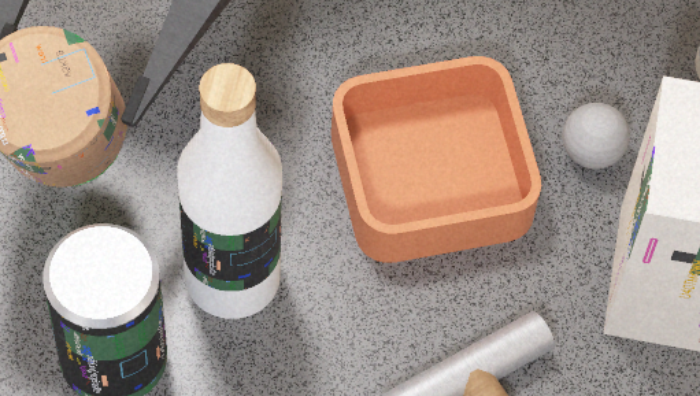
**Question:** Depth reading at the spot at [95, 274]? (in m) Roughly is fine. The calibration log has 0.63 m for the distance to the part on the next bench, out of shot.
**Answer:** 1.2 m.

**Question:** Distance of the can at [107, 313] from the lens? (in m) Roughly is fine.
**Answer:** 1.2 m.

